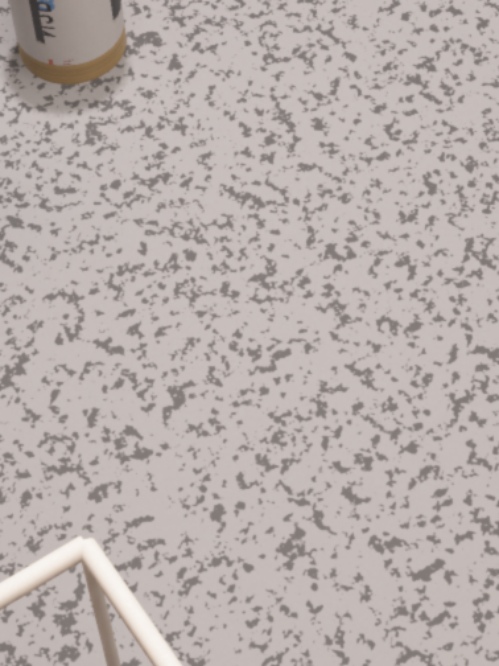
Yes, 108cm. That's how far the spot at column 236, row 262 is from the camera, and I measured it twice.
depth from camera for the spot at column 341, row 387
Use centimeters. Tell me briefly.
It's 102.9cm away.
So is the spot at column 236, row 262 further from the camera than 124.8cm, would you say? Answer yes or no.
no
